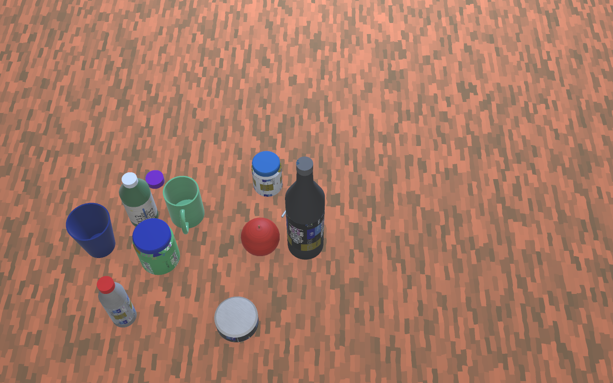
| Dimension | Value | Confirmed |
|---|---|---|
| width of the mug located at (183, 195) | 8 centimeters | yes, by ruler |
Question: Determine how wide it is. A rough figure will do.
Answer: 8 centimeters

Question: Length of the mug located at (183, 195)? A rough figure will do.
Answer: 13 centimeters

